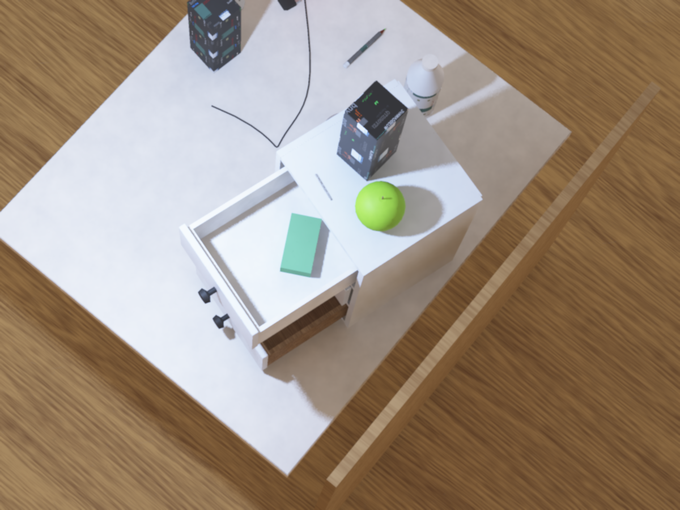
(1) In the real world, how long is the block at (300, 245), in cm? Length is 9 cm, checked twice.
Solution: 9 cm end to end.
